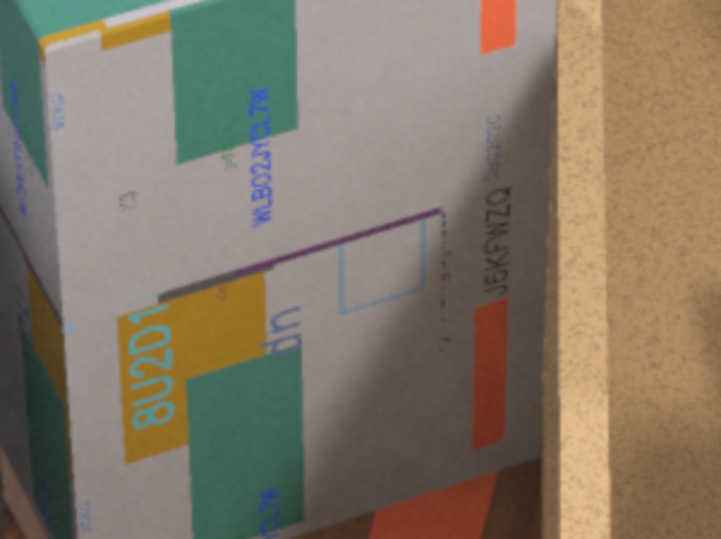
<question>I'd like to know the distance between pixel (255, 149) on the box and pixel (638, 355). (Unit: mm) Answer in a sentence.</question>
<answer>The direct distance between pixel (255, 149) on the box and pixel (638, 355) works out to 145mm.</answer>
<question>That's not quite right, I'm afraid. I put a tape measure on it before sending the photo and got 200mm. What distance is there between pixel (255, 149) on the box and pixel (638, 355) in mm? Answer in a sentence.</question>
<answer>In the real scene, pixel (255, 149) on the box and pixel (638, 355) are separated by 200mm, point to point.</answer>
